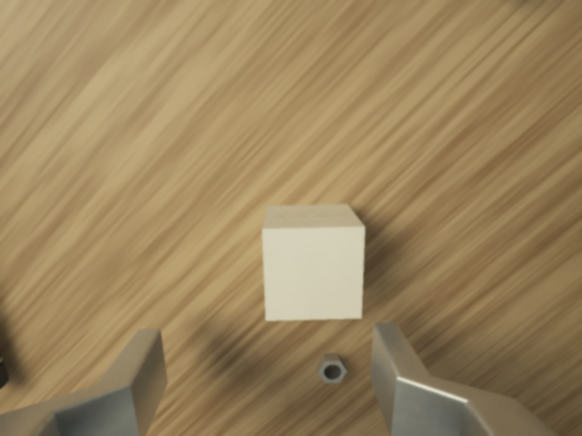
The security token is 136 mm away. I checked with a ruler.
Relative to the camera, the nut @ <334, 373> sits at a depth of 138 mm.
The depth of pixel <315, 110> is 115 mm.
